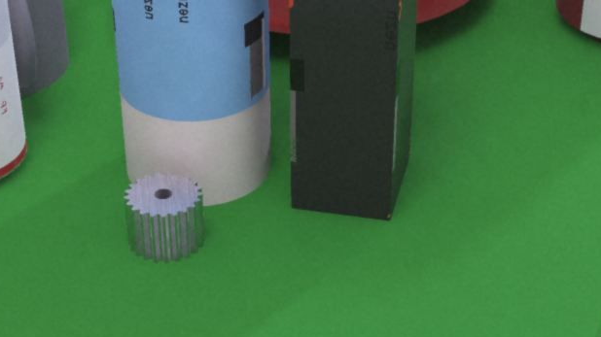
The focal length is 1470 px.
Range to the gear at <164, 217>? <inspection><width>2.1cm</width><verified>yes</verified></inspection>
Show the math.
Real span ≈ 2.1 cm (from the question)
Edges: (127, 220), (202, 214)
Apparent span = √((202 − 127)² + (220 − 214)²) = 75 px
Distance = focal length × real span / apparent span = 1470 × 2.1 / 75 = 41.2 cm
